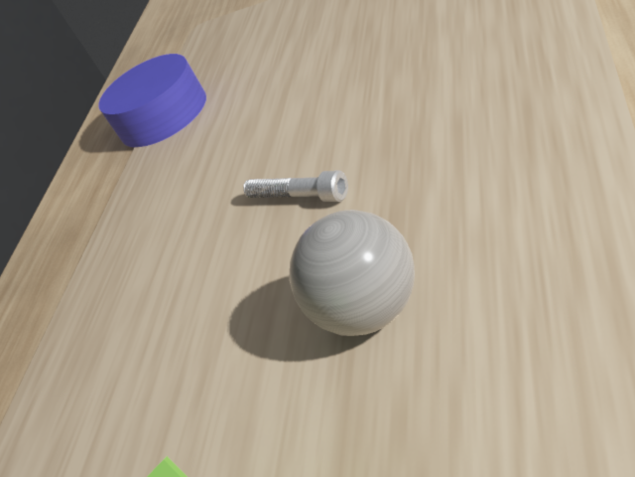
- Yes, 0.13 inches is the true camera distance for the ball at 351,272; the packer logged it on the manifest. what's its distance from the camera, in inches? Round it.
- I think there's been a mix-up: it looks like 9 inches, not 0.13 inches.
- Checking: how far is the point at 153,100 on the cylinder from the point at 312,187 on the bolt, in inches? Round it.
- 5 inches
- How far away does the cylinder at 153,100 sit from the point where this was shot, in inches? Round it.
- 15 inches
